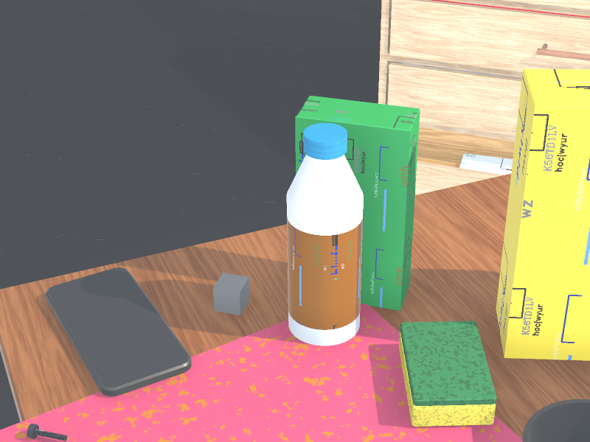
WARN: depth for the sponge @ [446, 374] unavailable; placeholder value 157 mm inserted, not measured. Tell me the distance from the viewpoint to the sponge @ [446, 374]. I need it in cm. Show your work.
True size ≈ 5.8 cm
Opposite edges: (403, 374), (489, 372)
Apparent size = √((489 - 403)² + (374 - 372)²) = 86 px
Focal length ≈ 1060 px
Depth = focal length × true size / apparent size = 1060 × 5.8 / 86 = 71.5 cm
